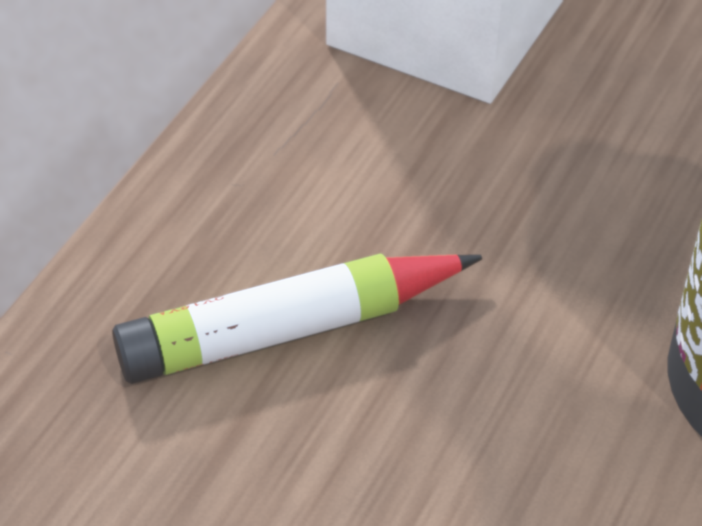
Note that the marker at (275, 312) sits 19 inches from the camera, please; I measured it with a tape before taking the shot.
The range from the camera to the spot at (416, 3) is 22 inches.
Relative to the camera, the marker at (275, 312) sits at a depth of 19 inches.
